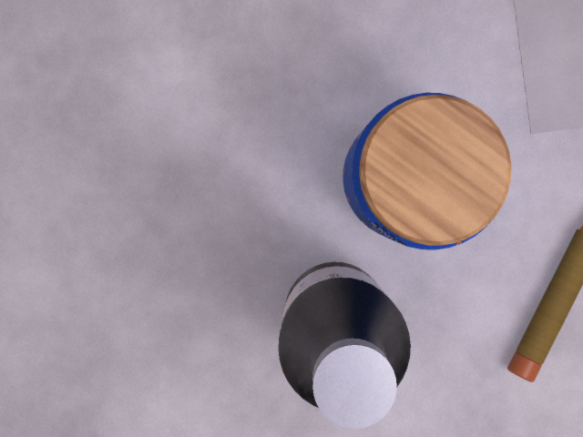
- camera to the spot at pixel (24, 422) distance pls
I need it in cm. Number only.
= 58.6
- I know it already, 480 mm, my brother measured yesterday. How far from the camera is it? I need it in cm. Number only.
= 48
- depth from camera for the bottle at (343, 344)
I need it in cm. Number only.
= 29.1
